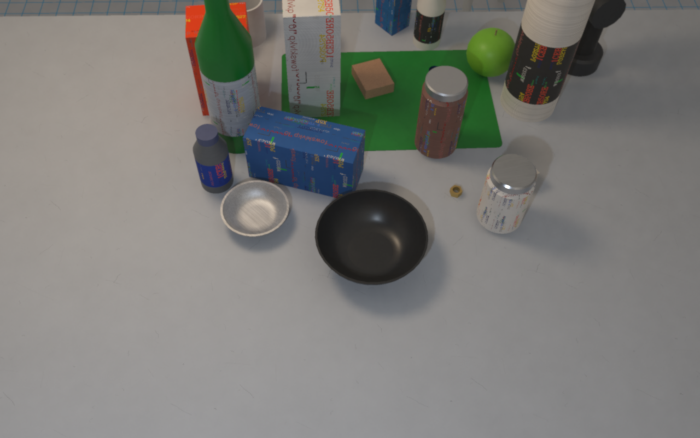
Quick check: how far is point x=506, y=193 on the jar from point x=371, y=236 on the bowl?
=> ~195mm.
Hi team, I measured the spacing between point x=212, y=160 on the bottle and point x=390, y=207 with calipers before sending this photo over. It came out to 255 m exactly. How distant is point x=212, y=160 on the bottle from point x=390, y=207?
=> About 255mm, going by the photo. Is 255 m a typo?
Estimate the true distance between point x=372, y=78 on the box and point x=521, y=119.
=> ~248mm.
